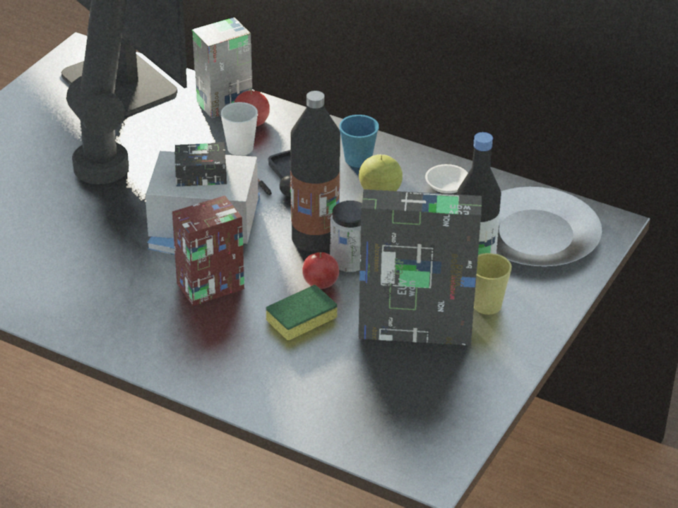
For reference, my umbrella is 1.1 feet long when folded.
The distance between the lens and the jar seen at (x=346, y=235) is 10 feet.
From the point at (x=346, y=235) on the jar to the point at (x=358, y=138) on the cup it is 1 foot.
